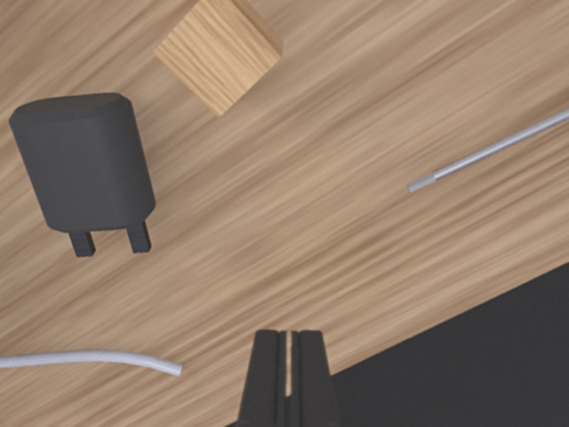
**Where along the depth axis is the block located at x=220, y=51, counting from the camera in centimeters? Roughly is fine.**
14

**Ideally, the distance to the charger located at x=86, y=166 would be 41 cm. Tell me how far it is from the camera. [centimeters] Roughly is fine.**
16

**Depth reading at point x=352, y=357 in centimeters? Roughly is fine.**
23

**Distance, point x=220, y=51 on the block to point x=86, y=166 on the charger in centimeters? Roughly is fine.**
6

